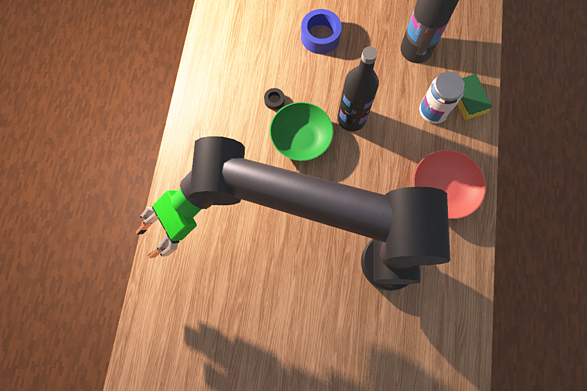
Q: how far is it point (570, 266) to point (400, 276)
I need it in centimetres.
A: 142 cm.
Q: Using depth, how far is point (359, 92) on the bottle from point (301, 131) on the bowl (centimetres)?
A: 23 cm.
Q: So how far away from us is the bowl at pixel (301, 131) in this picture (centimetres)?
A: 126 cm.
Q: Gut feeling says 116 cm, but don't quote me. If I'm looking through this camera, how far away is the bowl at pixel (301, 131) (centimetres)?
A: 126 cm.
